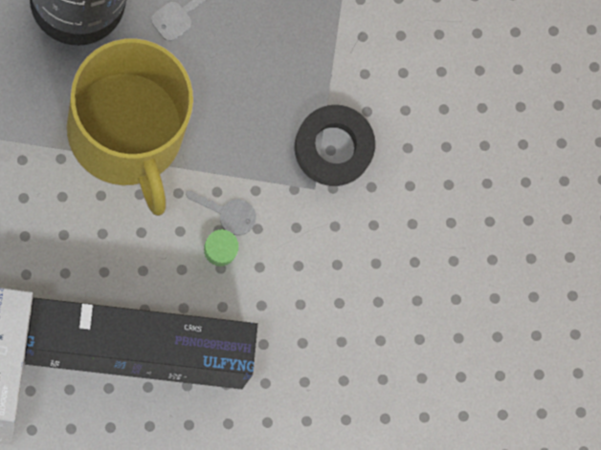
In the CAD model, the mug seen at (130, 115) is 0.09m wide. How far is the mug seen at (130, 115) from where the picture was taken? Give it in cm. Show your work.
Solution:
Real size ≈ 9.0 cm (from the question)
Edge pixels: (69, 106), (183, 136)
Size in pixels = sqrt((183 - 69)^2 + (136 - 106)^2) = 118 px
Focal length ≈ 3080 px
Distance from the camera = focal length * real size / size in pixels = 3080 * 9.0 / 118 = 234.9 cm
